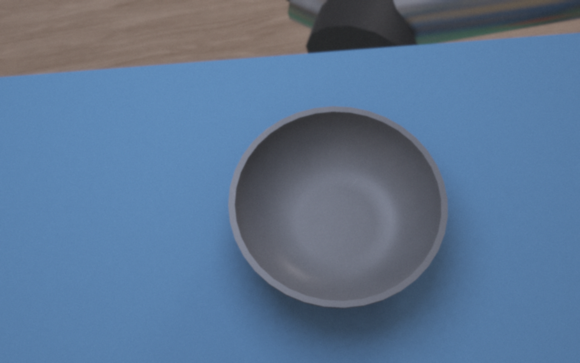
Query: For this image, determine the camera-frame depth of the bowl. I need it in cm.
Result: About 44.6 cm.
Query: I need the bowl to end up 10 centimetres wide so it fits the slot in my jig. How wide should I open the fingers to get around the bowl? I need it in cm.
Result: Close to 10.1 cm.
